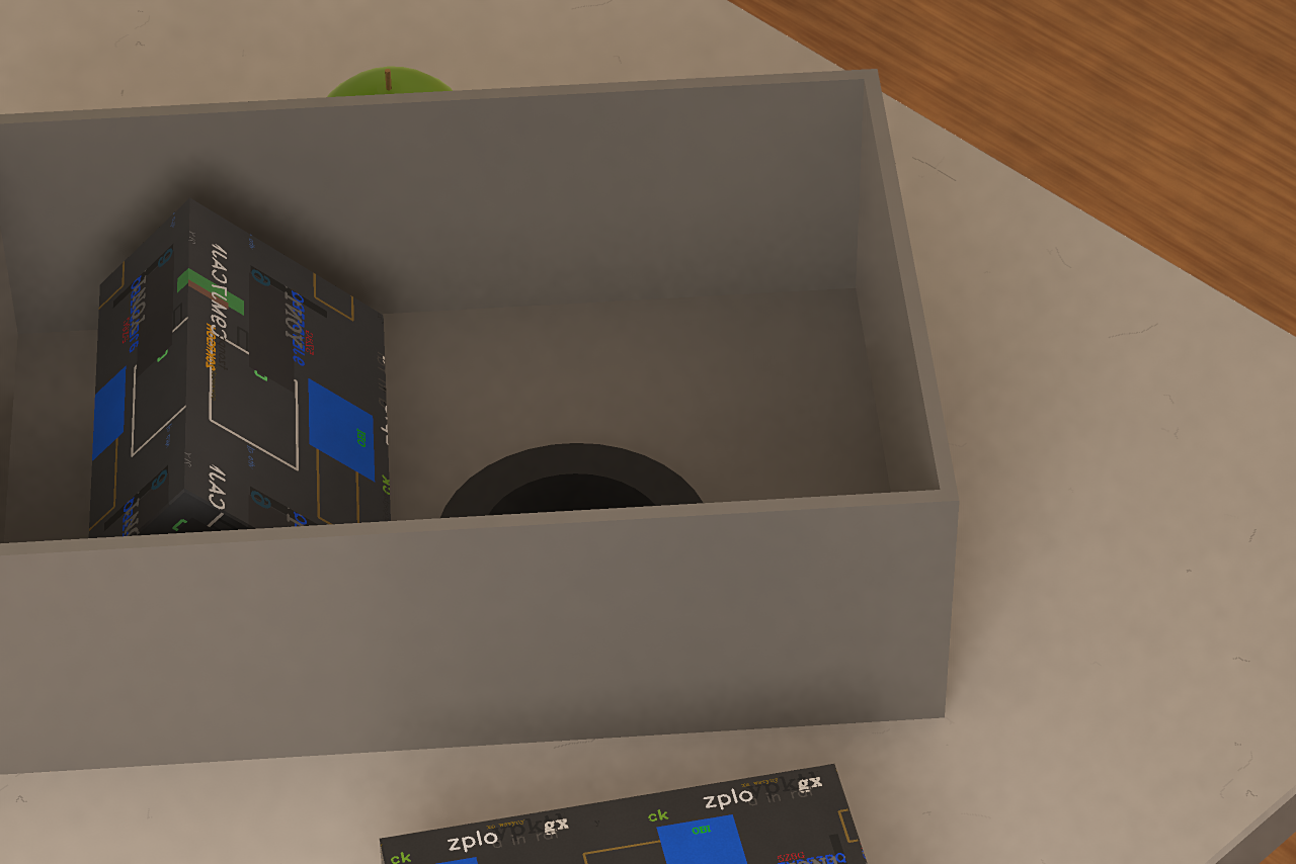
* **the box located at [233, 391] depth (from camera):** 4.9 ft
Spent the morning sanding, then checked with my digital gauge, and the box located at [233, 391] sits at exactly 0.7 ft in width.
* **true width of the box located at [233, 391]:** 0.7 ft
